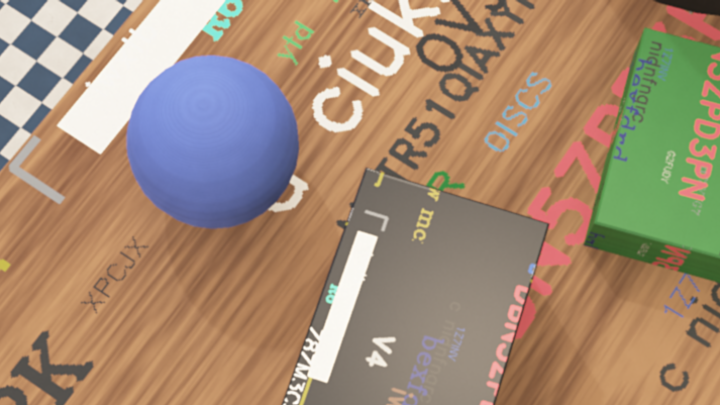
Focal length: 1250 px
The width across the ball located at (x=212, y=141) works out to 65 mm.
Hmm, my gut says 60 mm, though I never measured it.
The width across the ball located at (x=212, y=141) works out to 65 mm.
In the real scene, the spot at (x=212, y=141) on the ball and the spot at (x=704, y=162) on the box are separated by 194 mm, point to point.
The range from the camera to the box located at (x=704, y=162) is 495 mm.
